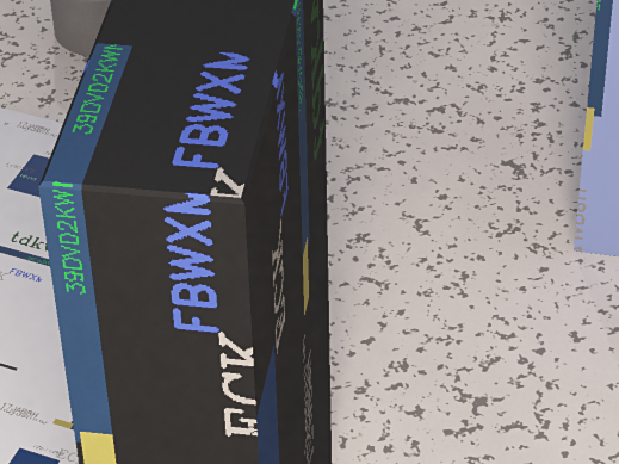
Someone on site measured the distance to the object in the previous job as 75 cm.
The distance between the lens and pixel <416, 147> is 63.8 cm.
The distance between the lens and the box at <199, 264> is 36.2 cm.
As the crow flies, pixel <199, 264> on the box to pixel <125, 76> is 4.1 cm.
